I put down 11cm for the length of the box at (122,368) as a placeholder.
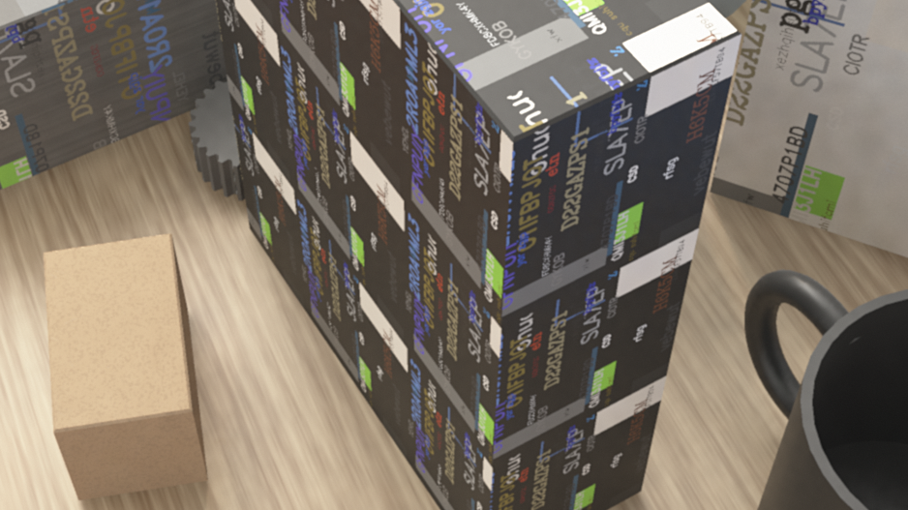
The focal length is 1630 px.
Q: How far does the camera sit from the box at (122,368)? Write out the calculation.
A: Actual size ≈ 8.1 cm
Endpoints: (105, 243), (135, 491)
Apparent size = √((135 - 105)² + (491 - 243)²) = 250 px
Distance from the camera = focal length × actual size / apparent size = 1630 × 8.1 / 250 = 52.8 cm
